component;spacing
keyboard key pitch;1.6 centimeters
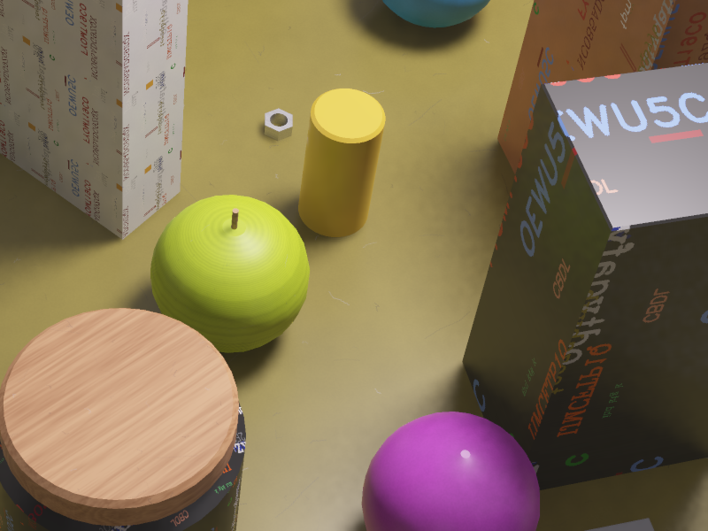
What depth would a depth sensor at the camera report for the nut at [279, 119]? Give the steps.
True size ≈ 1.3 cm
Endpoints: (264, 124), (292, 124)
Apparent size = 292 − 264 = 28 px
Focal length ≈ 1630 px
Distance from the camera = focal length × true size / apparent size = 1630 × 1.3 / 28 = 75.7 cm
